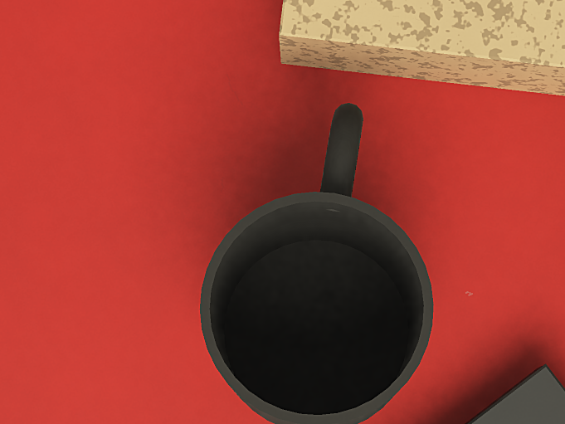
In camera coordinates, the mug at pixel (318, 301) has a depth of 61.5cm.
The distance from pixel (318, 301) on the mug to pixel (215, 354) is 9.5cm.
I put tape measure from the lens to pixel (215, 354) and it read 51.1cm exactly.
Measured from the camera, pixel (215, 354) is 51.1cm away.
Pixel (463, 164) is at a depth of 60.7cm.
